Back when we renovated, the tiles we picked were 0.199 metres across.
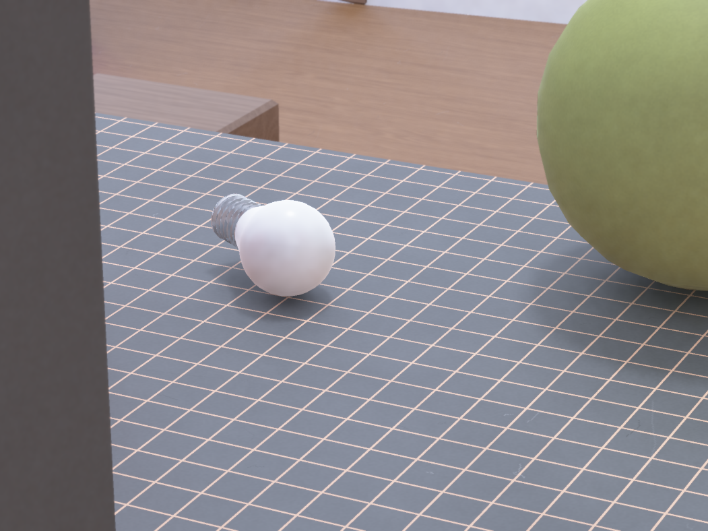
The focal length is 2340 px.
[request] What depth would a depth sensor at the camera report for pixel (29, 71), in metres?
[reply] 0.247 metres
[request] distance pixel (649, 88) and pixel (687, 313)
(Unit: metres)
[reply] 0.058 metres
